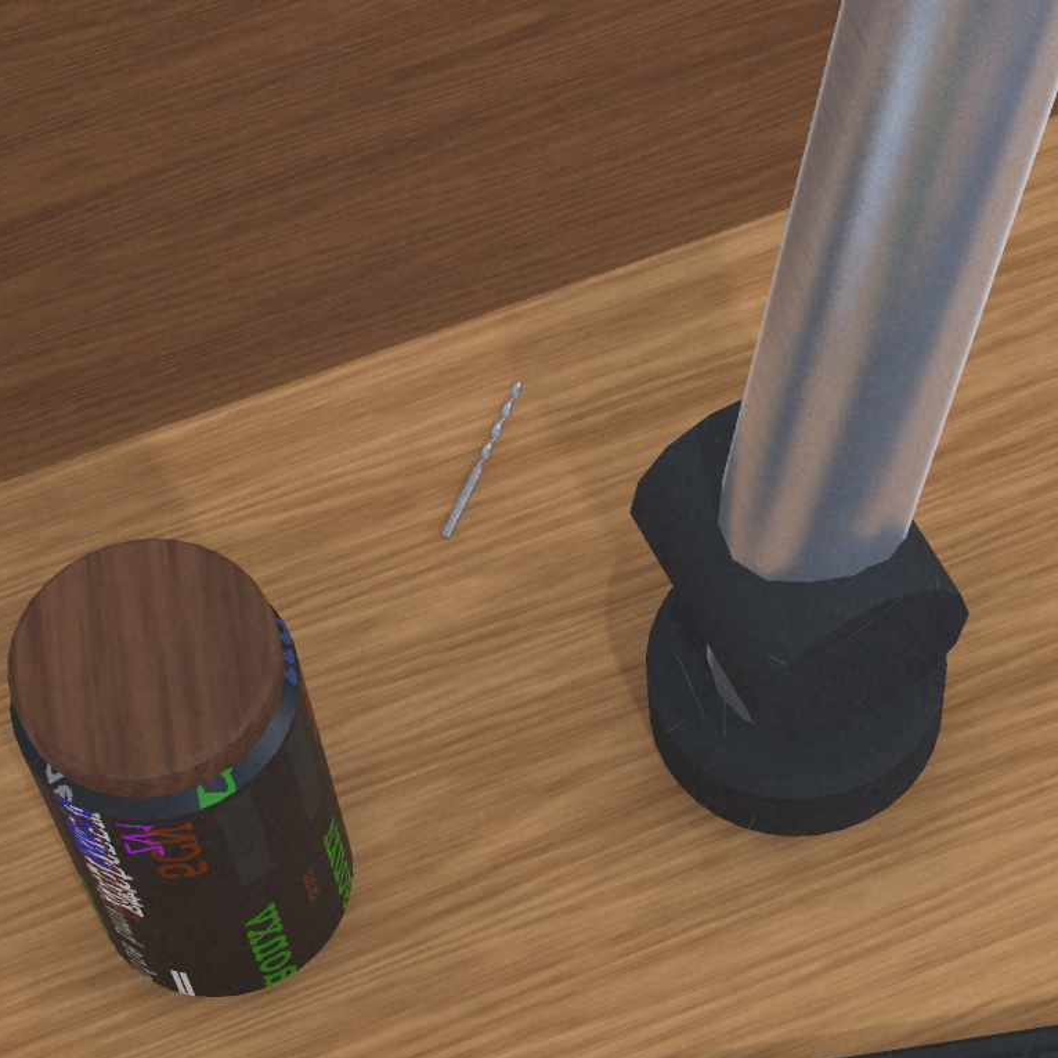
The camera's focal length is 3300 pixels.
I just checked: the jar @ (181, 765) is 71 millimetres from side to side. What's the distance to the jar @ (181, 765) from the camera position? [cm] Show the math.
Physical size ≈ 7.1 cm (your figure)
Edge pixels: (55, 824), (311, 710)
Apparent size = √((311 − 55)² + (824 − 710)²) = 280 px
Distance from the camera = focal length × physical size / apparent size = 3300 × 7.1 / 280 = 83.7 cm
